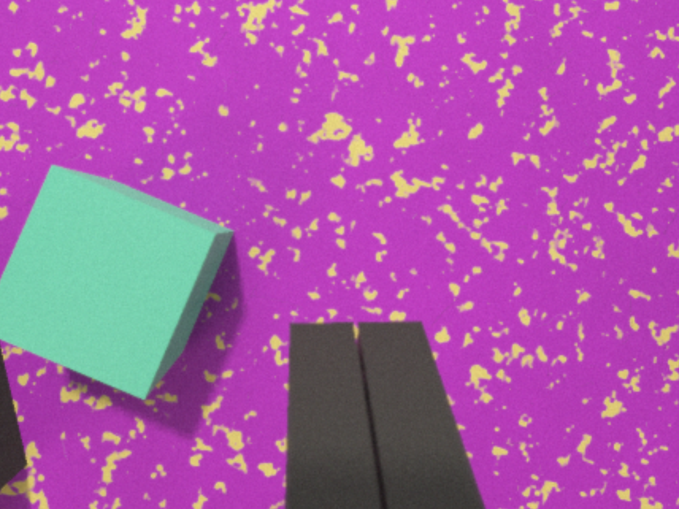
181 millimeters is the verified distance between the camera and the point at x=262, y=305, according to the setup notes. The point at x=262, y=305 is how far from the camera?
181 millimeters.
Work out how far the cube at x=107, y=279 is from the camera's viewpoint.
127 millimeters.
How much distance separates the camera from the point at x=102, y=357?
129 millimeters.
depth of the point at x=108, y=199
126 millimeters.
